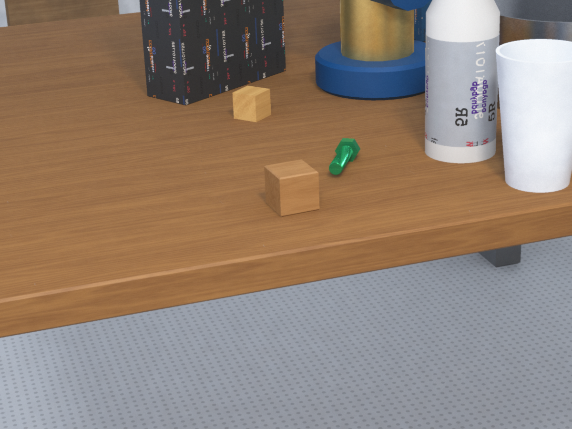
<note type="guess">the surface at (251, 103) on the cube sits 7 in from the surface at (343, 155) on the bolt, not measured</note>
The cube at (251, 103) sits 46.8 in from the camera.
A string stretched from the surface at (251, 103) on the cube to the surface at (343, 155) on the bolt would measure 6.7 in.
